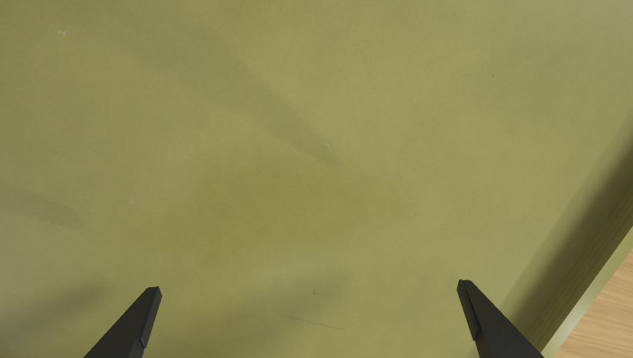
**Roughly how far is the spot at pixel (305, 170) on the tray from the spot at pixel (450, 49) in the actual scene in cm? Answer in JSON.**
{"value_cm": 6.2}

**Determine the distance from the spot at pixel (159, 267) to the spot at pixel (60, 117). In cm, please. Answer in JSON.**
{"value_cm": 6}

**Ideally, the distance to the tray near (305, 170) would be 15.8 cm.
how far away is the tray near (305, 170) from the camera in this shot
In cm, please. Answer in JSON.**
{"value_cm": 15.6}

